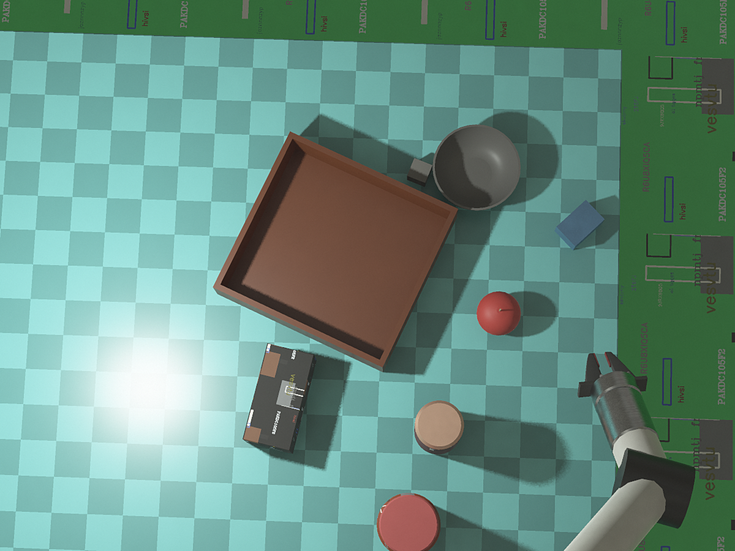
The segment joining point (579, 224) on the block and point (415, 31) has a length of 1.16 m.
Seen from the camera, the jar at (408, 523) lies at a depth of 2.25 m.
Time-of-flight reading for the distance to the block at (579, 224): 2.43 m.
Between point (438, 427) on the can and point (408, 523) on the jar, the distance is 0.14 m.
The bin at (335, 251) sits 2.46 m from the camera.
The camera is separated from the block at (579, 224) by 2.43 m.
